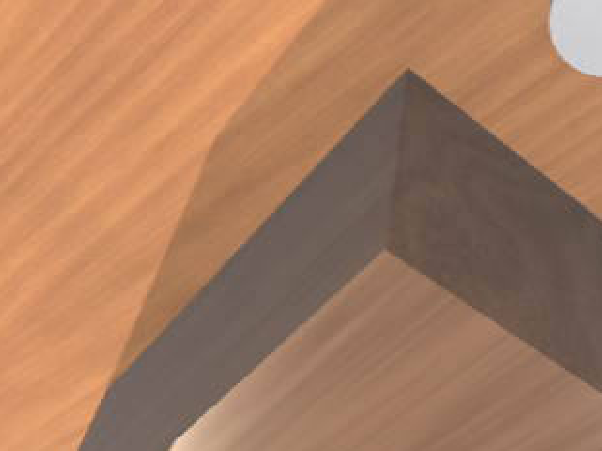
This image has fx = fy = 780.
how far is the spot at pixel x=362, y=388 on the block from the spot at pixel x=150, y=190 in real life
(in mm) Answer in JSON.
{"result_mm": 58}
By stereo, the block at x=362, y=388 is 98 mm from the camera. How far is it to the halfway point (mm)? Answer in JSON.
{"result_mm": 49}
